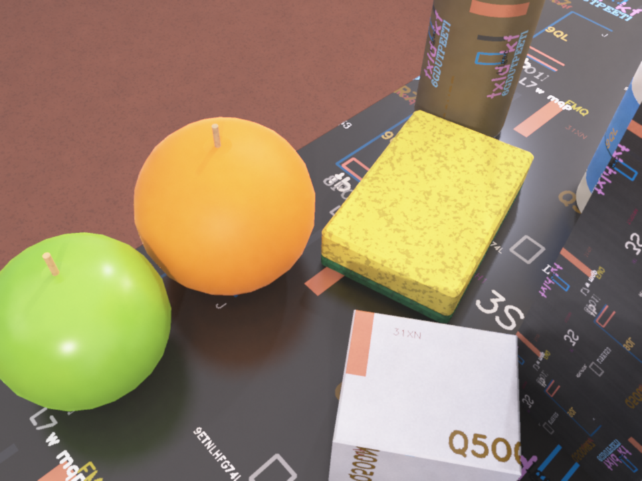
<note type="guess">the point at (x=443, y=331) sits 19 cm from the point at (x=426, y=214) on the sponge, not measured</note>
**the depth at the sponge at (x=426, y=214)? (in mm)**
Maybe 289 millimetres.

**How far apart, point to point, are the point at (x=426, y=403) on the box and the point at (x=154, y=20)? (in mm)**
It's about 1626 millimetres.

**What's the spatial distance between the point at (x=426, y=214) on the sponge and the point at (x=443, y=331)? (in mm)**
My estimate is 75 millimetres.

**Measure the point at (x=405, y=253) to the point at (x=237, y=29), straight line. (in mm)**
I'd say 1473 millimetres.

